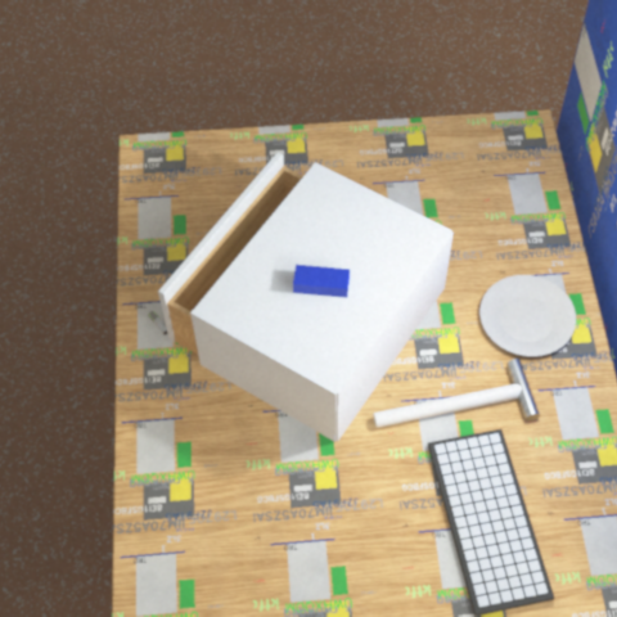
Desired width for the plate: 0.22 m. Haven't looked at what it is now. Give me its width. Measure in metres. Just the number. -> 0.17
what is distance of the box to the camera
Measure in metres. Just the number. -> 1.9
